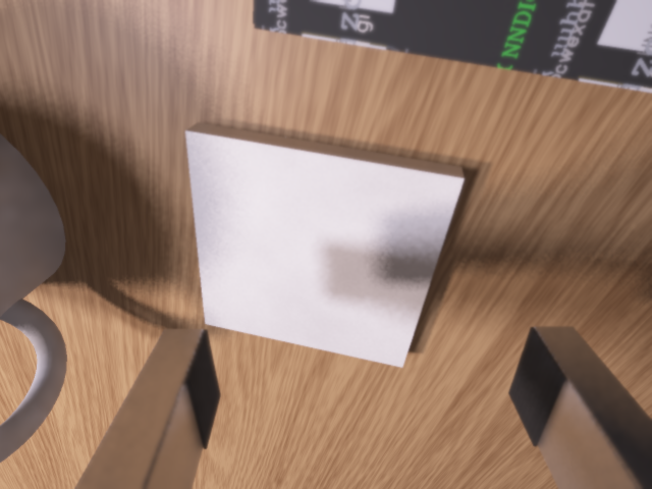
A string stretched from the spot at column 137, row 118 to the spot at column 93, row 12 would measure 0.029 m.
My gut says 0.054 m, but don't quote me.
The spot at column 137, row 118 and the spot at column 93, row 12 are 0.029 m apart.
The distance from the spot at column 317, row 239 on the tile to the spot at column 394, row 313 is 0.038 m.
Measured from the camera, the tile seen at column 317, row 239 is 0.128 m away.
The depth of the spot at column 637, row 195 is 0.11 m.
